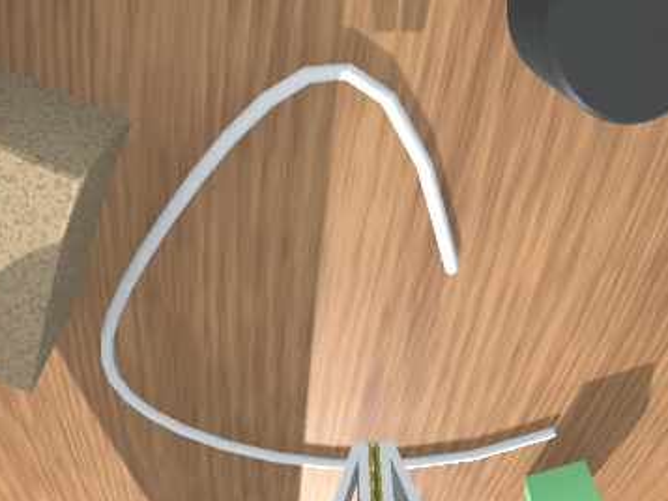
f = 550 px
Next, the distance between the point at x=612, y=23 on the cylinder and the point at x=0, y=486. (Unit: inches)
Approx. 11.8 inches.
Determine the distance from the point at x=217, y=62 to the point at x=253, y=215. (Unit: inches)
Approx. 1.7 inches.
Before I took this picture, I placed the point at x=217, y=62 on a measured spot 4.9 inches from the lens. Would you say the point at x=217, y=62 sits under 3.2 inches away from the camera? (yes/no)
No.
